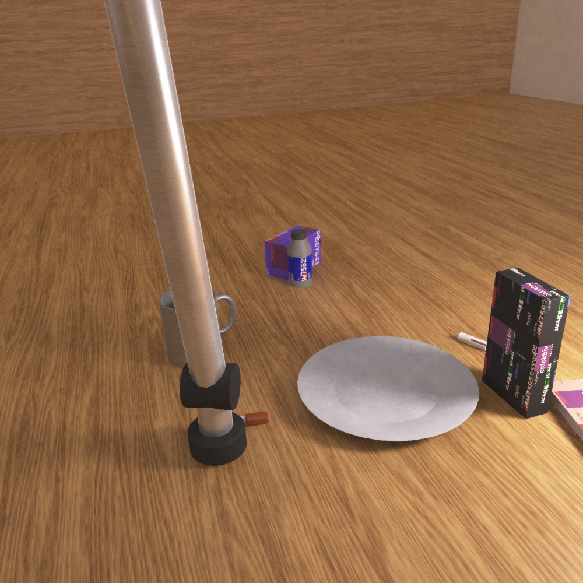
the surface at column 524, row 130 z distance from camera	253.2 cm.
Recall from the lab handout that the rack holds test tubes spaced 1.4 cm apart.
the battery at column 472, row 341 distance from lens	90.5 cm.
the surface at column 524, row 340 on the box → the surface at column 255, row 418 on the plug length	36.3 cm.
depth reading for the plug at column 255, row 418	74.8 cm.
